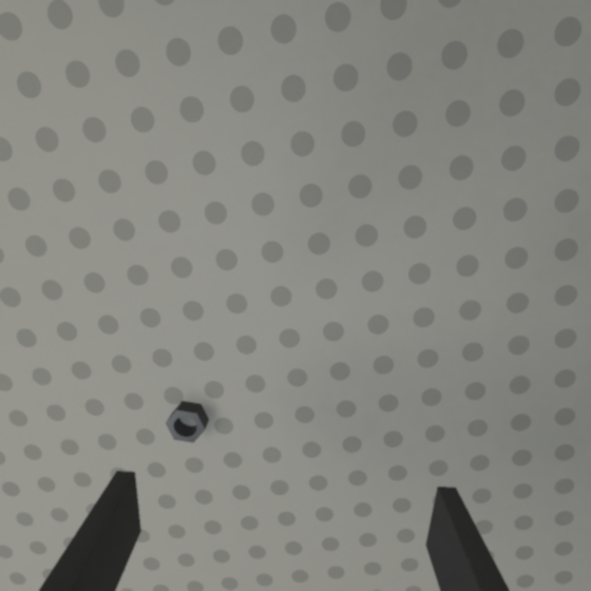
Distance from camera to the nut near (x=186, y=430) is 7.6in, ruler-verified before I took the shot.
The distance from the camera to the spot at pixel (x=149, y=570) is 8.8in.
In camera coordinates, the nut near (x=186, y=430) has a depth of 7.6in.
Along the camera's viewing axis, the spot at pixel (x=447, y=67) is 5.8in out.
